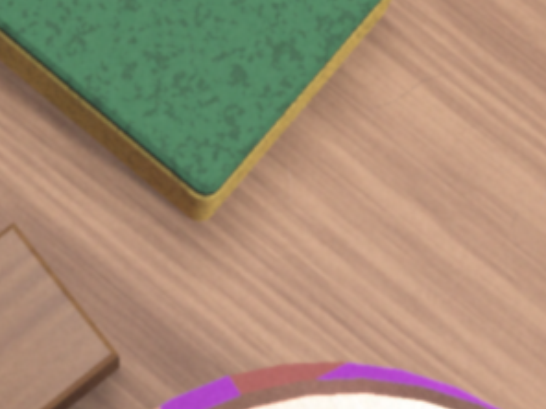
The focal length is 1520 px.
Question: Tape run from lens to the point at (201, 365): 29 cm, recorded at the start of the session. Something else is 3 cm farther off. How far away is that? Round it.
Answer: That comes to 32 cm.

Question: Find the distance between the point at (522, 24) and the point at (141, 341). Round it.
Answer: It comes to 10 cm.

